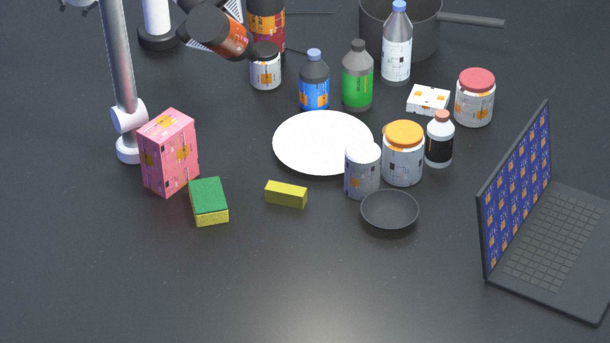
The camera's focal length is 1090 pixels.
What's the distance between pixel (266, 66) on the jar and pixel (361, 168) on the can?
~0.43 m.

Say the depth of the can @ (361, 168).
~2.19 m.

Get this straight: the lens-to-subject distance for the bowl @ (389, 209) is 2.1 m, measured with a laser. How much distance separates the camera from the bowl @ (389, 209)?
2.1 m.

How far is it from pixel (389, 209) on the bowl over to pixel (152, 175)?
~0.46 m.

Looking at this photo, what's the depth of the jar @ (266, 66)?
~2.34 m.

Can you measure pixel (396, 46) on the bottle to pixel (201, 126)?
~0.45 m.

